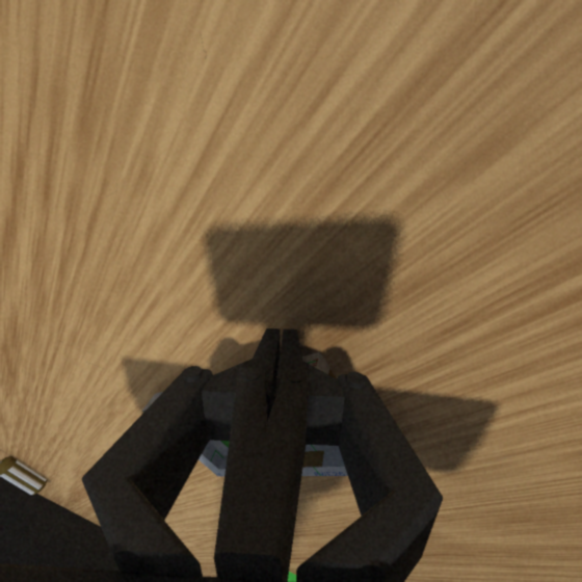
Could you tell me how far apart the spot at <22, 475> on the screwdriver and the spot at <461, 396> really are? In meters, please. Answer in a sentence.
Taking depth into account, the spot at <22, 475> on the screwdriver and the spot at <461, 396> are 0.474 m apart.

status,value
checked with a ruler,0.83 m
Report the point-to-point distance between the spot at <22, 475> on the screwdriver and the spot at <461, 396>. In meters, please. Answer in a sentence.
The 3D distance between the spot at <22, 475> on the screwdriver and the spot at <461, 396> comes to 0.83 m.

